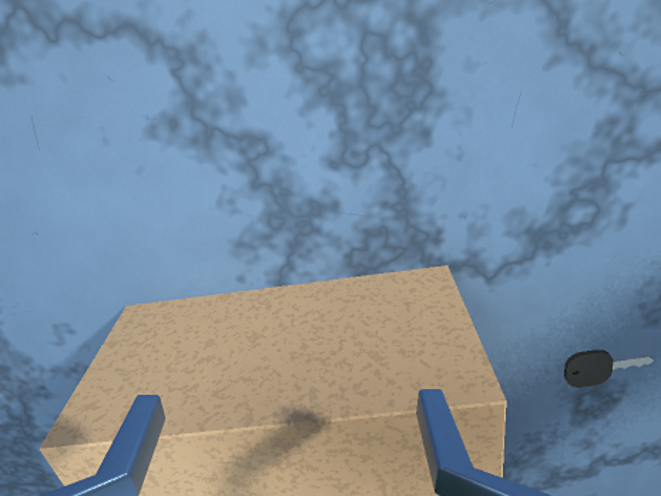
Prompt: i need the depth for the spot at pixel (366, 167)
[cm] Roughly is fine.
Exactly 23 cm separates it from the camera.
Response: 23 cm.

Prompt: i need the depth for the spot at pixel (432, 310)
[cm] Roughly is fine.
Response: 23 cm.

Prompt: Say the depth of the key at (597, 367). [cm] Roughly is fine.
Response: 29 cm.

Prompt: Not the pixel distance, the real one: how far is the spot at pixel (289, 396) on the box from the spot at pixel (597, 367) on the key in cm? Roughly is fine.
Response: 21 cm.

